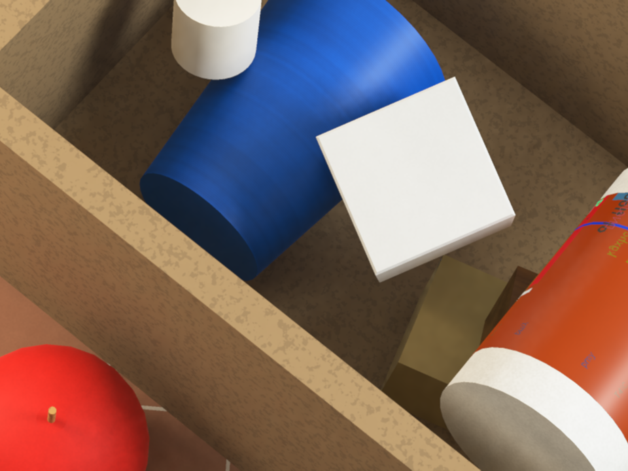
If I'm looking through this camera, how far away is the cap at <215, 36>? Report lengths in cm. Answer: Depth: 75 cm.
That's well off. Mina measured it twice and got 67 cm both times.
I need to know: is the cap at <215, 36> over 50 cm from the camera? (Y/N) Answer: Y
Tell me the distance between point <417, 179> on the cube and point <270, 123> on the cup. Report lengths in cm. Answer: I get 6 cm.
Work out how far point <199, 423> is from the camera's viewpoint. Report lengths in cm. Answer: Depth: 70 cm.
